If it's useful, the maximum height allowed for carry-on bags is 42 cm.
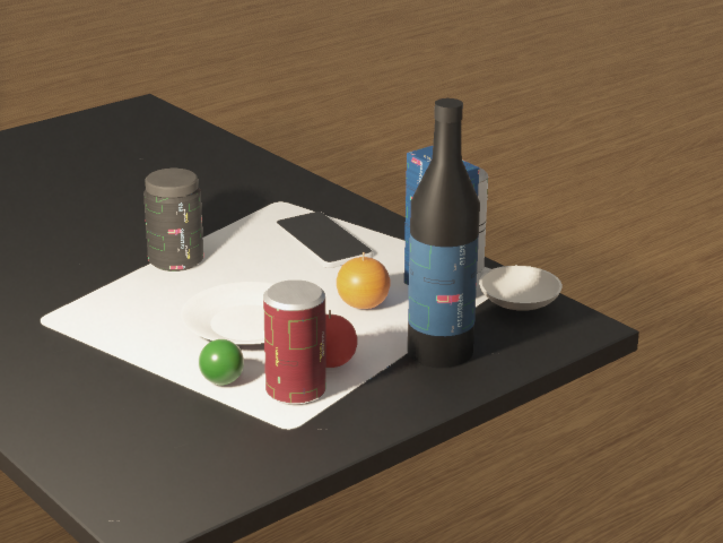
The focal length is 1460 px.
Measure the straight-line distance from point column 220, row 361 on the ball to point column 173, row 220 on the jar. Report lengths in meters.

~0.3 m.

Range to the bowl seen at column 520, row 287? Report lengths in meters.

~1.81 m.

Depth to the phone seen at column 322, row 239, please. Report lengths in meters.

~1.93 m.

